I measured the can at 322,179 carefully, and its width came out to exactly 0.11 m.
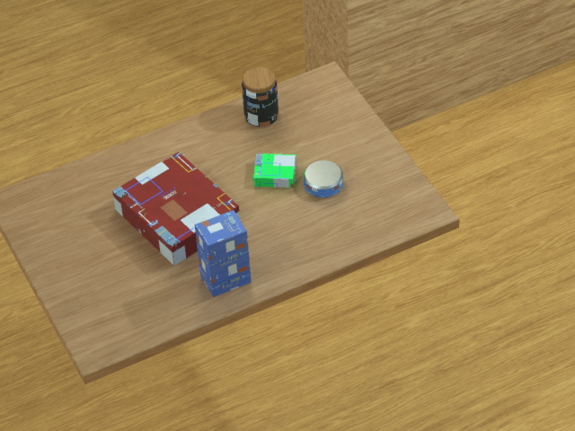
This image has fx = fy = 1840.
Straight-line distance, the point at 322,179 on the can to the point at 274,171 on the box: 0.15 m.
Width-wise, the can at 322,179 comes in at 0.11 m.
